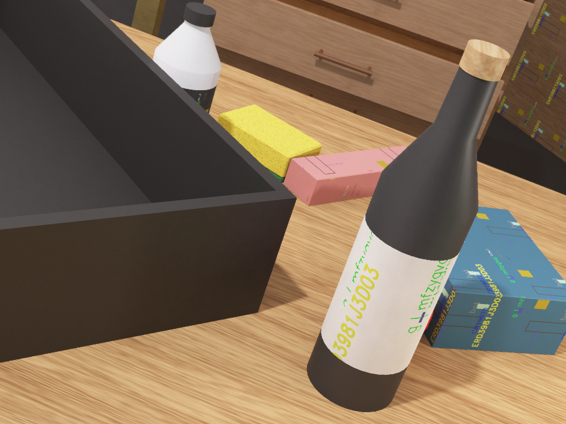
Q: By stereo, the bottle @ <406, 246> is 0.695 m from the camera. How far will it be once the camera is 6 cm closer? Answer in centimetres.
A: 63.5 cm
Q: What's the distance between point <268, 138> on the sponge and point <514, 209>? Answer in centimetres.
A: 32.5 cm
